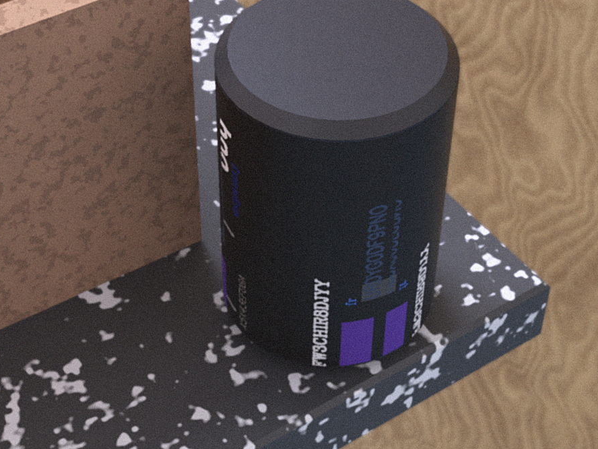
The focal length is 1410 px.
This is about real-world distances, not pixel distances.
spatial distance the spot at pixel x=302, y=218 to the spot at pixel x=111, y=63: 78 millimeters.
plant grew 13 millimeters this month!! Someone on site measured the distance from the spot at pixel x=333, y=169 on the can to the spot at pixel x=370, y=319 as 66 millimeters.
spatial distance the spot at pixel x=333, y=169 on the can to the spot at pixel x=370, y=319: 66 millimeters.
